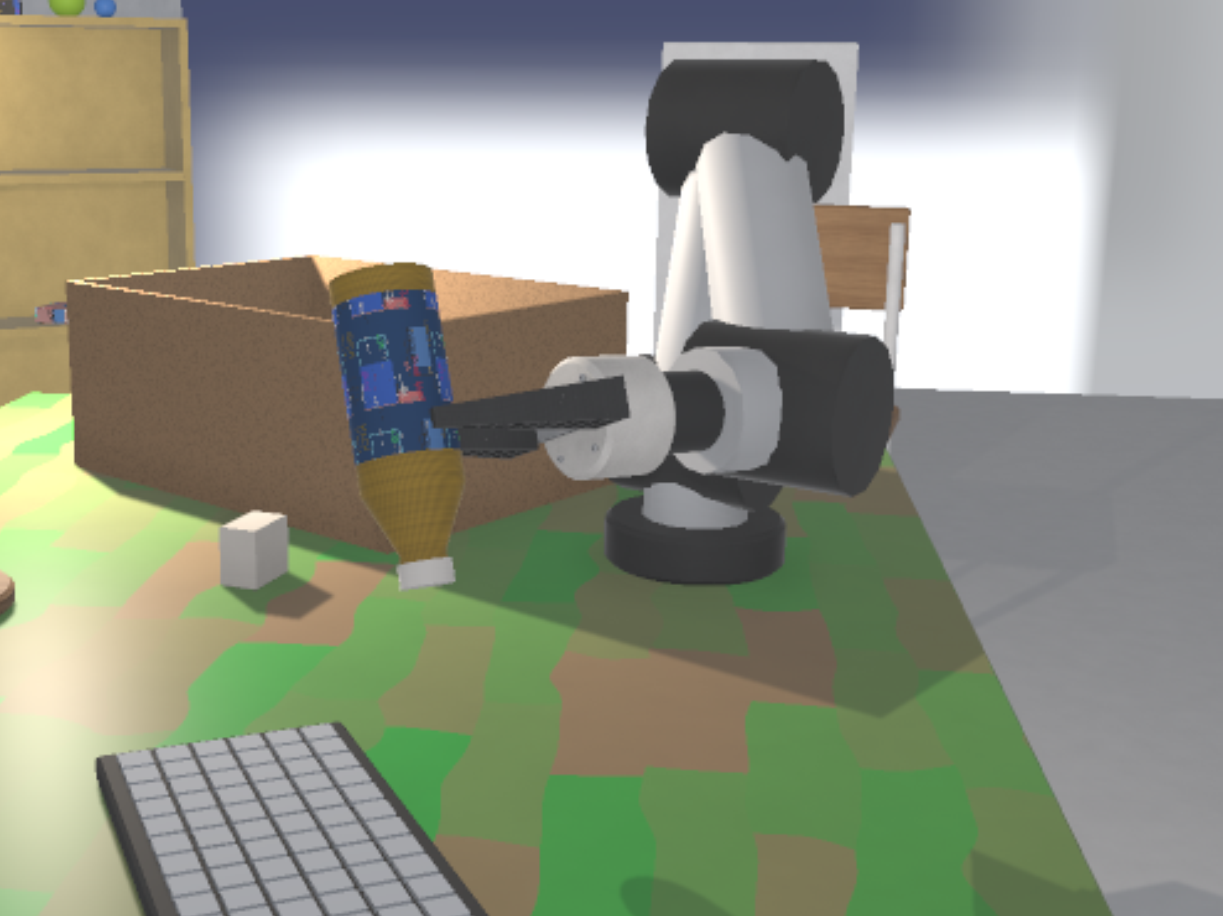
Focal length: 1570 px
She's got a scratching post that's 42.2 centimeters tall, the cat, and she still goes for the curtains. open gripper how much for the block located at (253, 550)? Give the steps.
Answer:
Depth: about 110.3 cm
Edge pixels: (222, 551), (286, 548)
Size in the image = sqrt((286 - 222)^2 + (551 - 548)^2) = 64 px
Real size = depth * size in the image / focal length = 110.3 * 64 / 1570 = 4.5 cm
